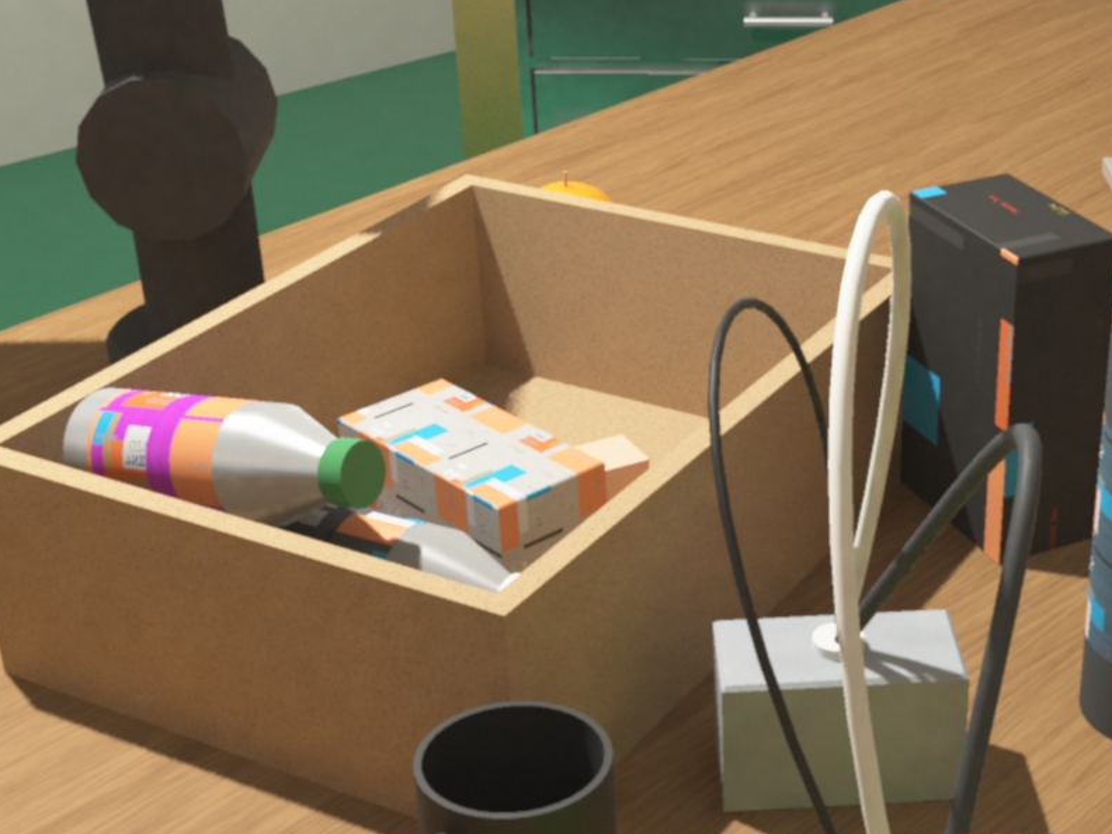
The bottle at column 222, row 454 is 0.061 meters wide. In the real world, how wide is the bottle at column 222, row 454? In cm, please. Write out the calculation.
Real span = 6.1 cm (as stated)
Answer: 6.1 cm
